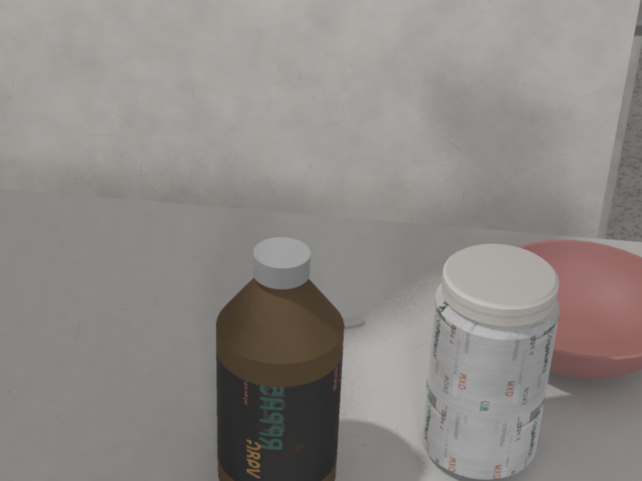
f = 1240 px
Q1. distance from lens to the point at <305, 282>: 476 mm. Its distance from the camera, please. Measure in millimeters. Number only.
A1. 476

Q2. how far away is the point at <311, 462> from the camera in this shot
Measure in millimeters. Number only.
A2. 500

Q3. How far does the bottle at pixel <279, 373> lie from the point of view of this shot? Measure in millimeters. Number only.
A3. 470

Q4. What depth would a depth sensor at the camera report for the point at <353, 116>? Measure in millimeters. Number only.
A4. 912

